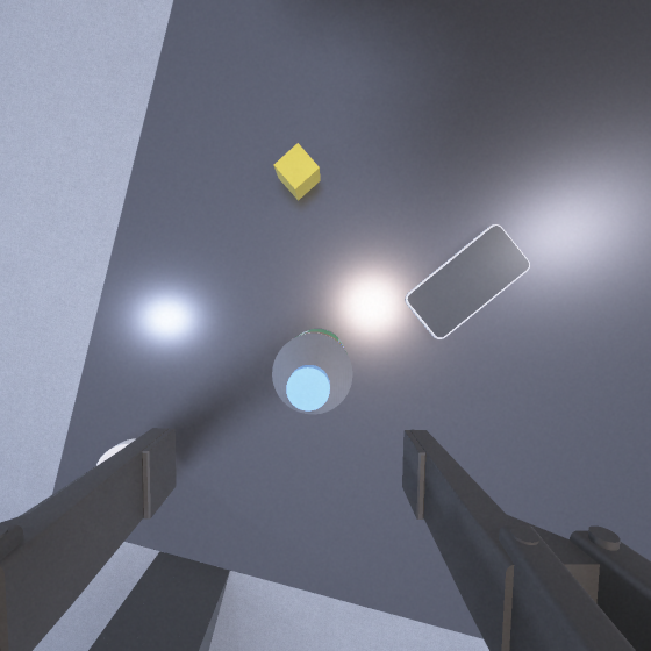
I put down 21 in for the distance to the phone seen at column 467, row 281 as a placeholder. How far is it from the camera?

approximately 15.7 in

